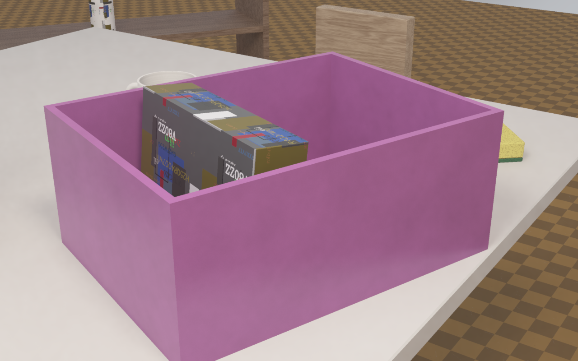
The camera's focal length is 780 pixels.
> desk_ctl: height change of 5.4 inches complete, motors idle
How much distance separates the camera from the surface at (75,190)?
32.8 inches.
